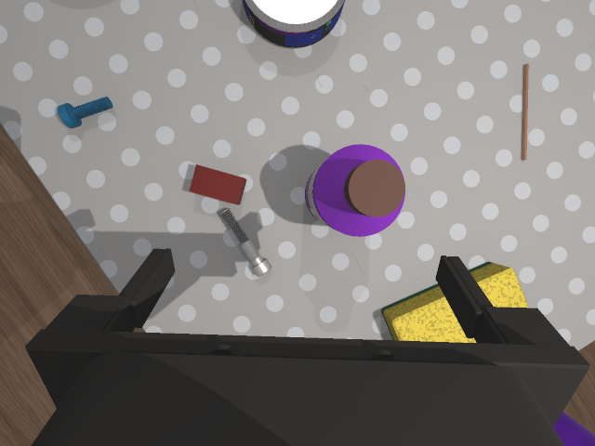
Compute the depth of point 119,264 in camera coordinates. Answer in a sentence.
The distance between the lens and point 119,264 is 29.4 centimetres.
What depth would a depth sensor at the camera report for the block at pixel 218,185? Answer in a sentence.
The block at pixel 218,185 sits 27.3 centimetres from the camera.
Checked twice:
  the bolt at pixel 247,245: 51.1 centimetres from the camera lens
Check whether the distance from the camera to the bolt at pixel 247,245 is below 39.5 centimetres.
nope
